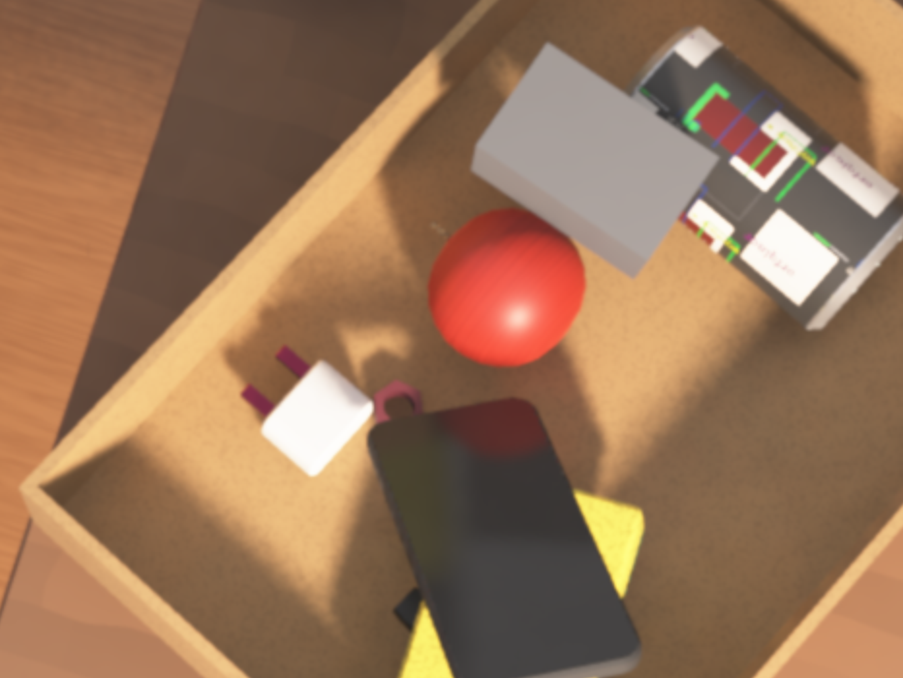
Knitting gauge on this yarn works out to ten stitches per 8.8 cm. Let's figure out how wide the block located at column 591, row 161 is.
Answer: 8 cm
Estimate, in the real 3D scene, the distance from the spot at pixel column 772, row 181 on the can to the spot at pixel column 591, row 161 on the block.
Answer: 9 cm
